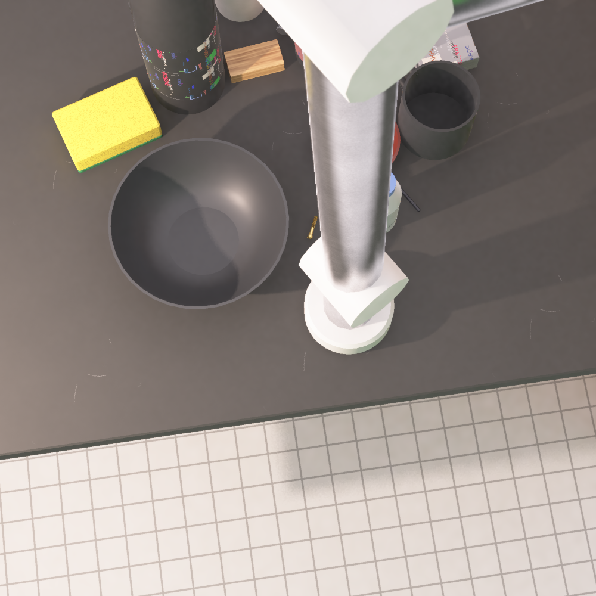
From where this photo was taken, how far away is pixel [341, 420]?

2.06 m

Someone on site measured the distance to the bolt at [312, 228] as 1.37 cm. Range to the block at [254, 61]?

1.41 m

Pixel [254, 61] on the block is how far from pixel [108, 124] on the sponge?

0.19 m

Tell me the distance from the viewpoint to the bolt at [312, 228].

Roughly 1.37 m. The 1.37 cm figure must have the wrong number or unit.

